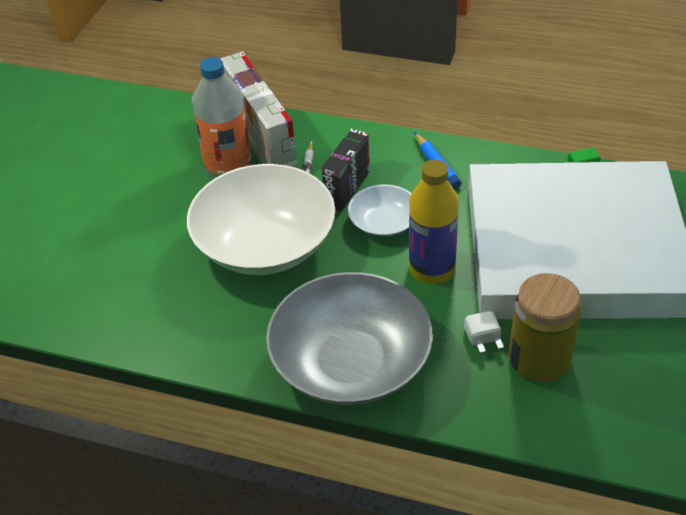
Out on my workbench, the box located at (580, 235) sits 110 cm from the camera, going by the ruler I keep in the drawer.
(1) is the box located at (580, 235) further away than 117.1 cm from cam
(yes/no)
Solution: No.
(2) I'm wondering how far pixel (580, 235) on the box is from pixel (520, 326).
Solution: Roughly 17.5 cm.
